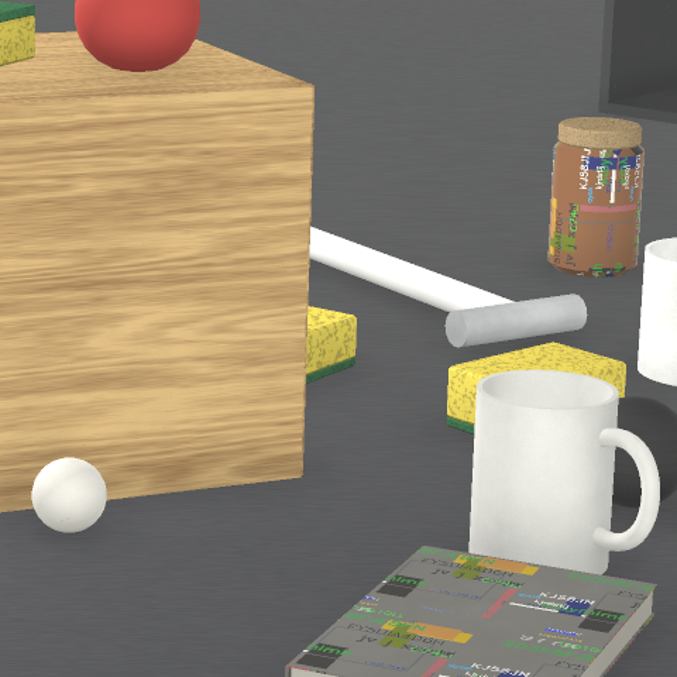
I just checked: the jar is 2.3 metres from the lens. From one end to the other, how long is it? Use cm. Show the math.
Depth ~ 230.0 cm (from the question)
Opposite edges: (592, 275), (600, 117)
Span in the image = sqrt((600 - 592)**2 + (275 - 117)**2) = 158 px
Focal length ~ 2670 px
Actual span = depth * span in the image / focal length = 230.0 * 158 / 2670 = 13.6 cm
